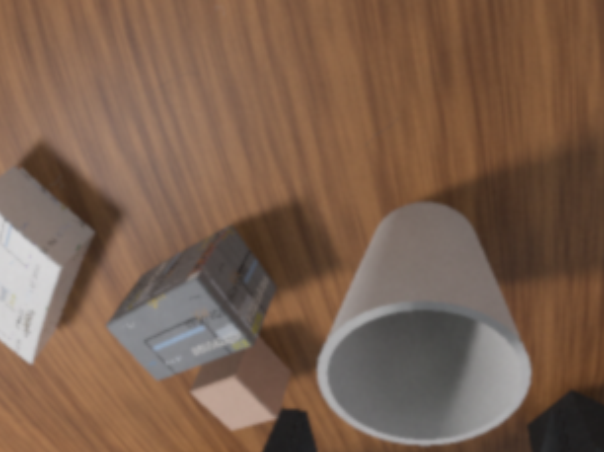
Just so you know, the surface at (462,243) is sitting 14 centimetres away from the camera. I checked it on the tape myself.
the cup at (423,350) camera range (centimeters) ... 16.2
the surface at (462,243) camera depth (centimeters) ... 14
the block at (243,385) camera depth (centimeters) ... 19.8
